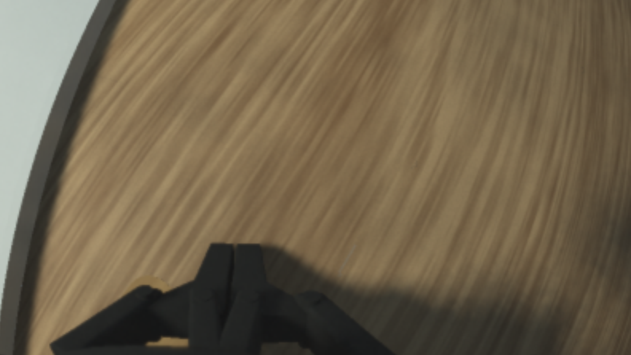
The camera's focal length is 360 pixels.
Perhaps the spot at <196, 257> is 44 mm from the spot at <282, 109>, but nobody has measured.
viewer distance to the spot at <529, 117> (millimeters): 142
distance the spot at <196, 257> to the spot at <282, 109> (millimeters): 61
